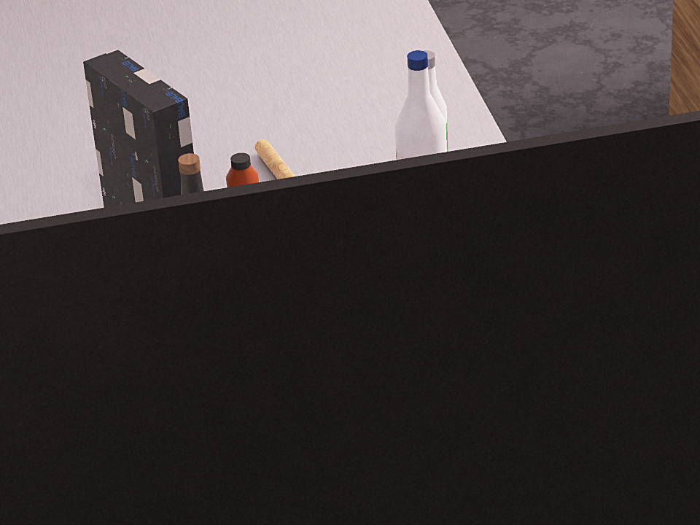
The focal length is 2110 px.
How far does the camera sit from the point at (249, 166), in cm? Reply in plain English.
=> Along the camera's viewing axis, the point at (249, 166) is 321 cm out.
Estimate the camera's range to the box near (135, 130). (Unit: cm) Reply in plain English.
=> Relative to the camera, the box near (135, 130) sits at a depth of 305 cm.
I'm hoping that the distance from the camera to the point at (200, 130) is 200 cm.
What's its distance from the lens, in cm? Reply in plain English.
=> Measured from the camera, the point at (200, 130) is 350 cm away.
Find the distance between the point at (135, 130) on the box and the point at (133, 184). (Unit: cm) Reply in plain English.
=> The segment joining the point at (135, 130) on the box and the point at (133, 184) has a length of 11 cm.
